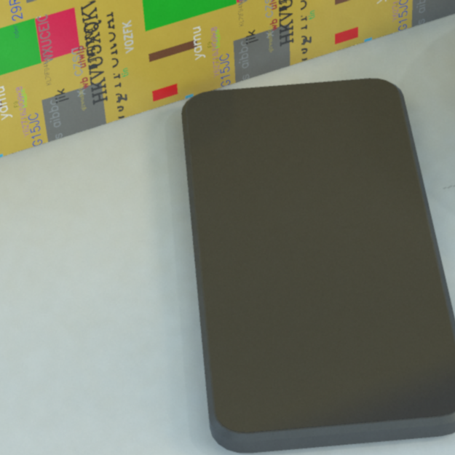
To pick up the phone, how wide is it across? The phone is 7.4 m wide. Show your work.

7.4 m can't be right, so I'll go by the picture.
Distance ~ 52.9 cm
Edge pixels: (196, 275), (439, 253)
Span in pixels = sqrt((439 - 196)**2 + (275 - 253)**2) = 244 px
Focal length ~ 1750 px
Real span = distance * span in pixels / focal length = 52.9 * 244 / 1750 = 7.4 cm
